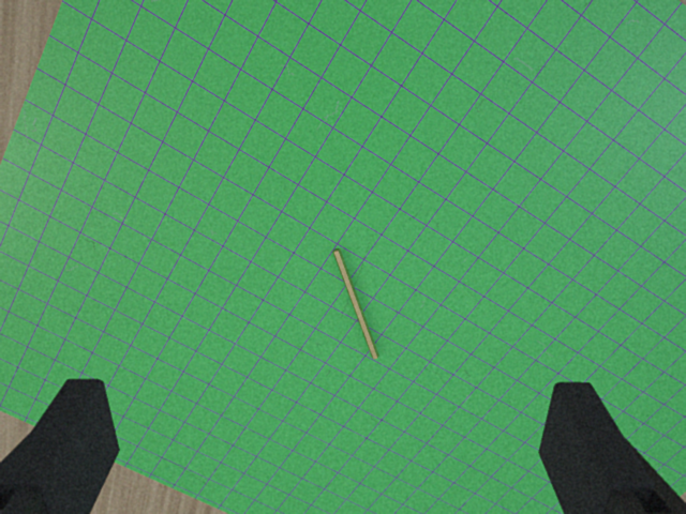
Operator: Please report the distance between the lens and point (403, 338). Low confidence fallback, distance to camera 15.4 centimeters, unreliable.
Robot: 23.1 centimeters
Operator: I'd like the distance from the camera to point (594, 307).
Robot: 22.3 centimeters
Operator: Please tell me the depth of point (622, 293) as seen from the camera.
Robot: 22.1 centimeters
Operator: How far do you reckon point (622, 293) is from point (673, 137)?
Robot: 6.3 centimeters
